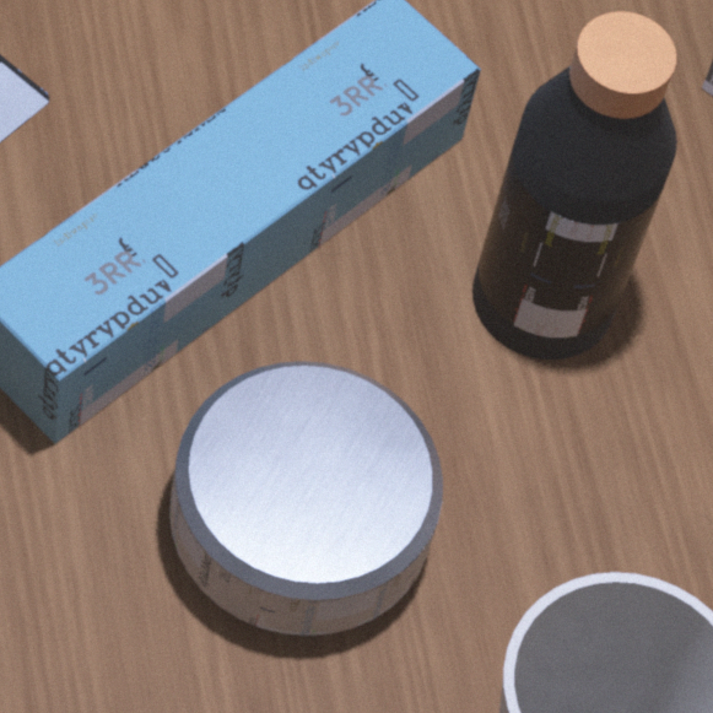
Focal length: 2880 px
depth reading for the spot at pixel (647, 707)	0.881 m
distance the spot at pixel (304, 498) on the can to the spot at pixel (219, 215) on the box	0.103 m
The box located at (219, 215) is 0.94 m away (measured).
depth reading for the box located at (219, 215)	0.94 m
